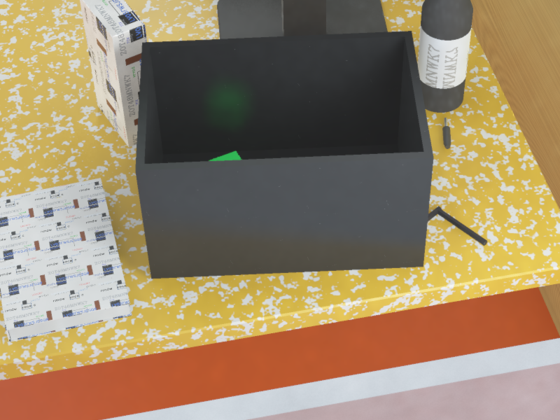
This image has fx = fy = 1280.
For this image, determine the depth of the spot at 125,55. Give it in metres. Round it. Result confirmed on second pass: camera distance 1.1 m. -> 1.1 m
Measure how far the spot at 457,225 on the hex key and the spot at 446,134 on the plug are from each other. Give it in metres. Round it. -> Approximately 0.1 m
